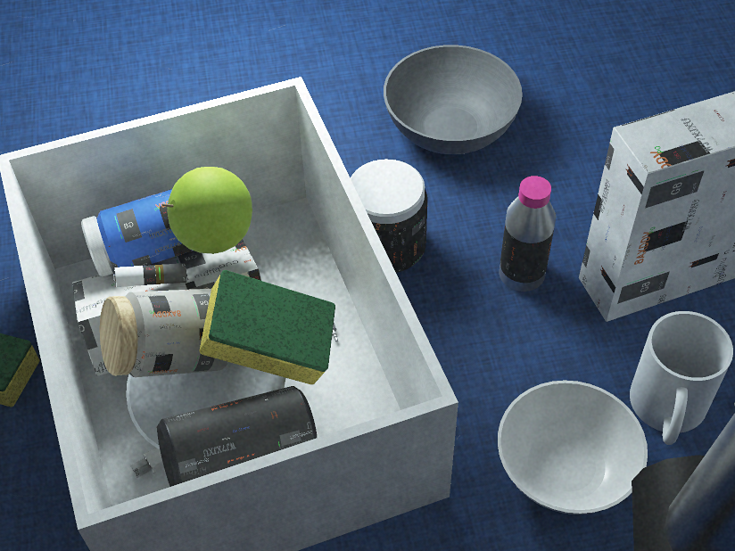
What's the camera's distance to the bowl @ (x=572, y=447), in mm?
987 mm

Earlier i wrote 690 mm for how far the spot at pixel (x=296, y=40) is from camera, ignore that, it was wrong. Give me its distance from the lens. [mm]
1348 mm

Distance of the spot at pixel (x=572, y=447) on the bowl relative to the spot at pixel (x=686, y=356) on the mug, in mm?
145 mm

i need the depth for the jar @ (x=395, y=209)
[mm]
1047 mm

